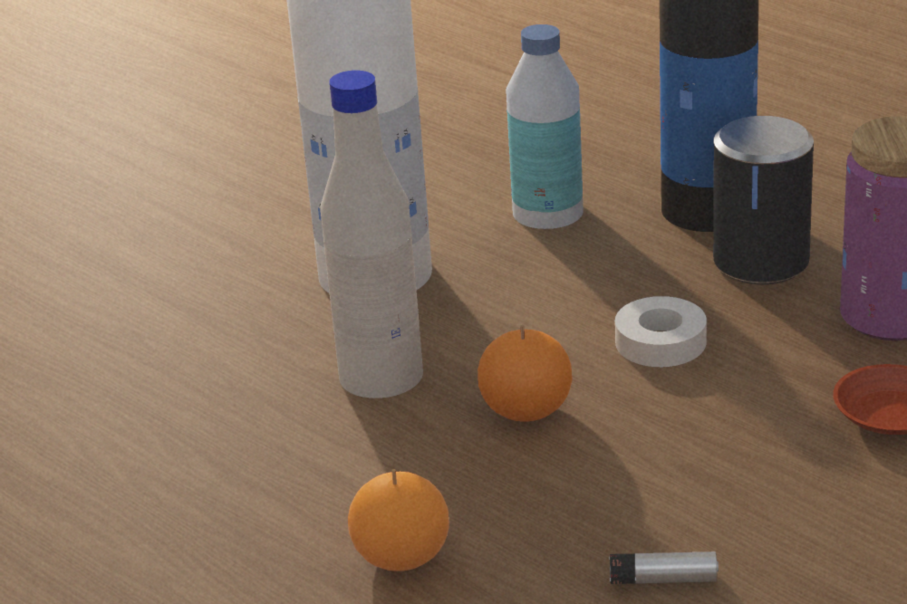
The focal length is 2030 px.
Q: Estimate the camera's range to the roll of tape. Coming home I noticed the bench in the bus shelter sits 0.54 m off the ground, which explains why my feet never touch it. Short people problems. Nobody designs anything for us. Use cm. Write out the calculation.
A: Physical size ≈ 6.5 cm
Endpoints: (615, 331), (706, 331)
Apparent size = 706 - 615 = 91 px
Depth = focal length × physical size / apparent size = 2030 × 6.5 / 91 = 145.0 cm
